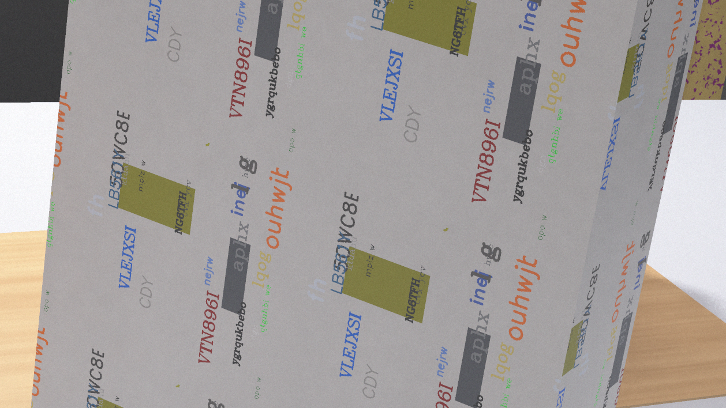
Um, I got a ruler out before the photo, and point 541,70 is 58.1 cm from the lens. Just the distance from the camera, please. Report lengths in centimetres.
58.1
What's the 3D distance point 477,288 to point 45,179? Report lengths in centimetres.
44.4
